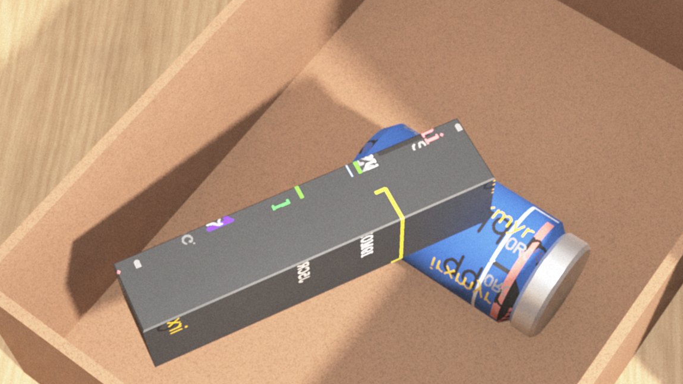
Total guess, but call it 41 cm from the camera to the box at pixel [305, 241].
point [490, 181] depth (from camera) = 67.3 cm
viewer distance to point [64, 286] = 71.6 cm
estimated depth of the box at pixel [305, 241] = 65.7 cm
